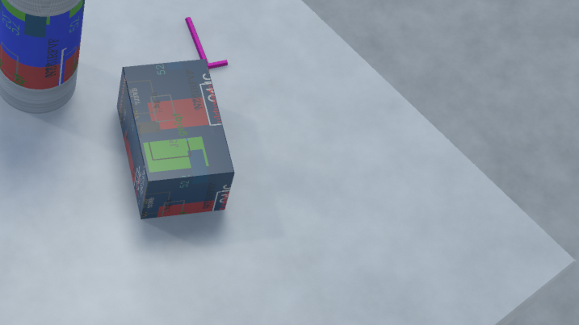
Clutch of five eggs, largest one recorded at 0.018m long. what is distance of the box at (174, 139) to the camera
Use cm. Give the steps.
True span: about 9.0 cm
Endpoints: (126, 148), (222, 127)
Apparent span = sqrt((222 - 126)^2 + (148 - 127)^2) = 98 px
Focal length: about 1630 px
Depth = focal length * true span / apparent span = 1630 * 9.0 / 98 = 149.7 cm
